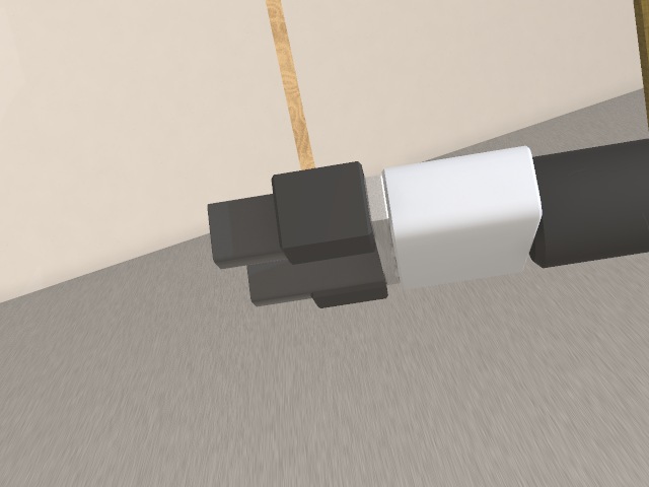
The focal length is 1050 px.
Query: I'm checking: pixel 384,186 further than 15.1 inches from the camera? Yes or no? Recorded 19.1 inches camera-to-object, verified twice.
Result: Yes.
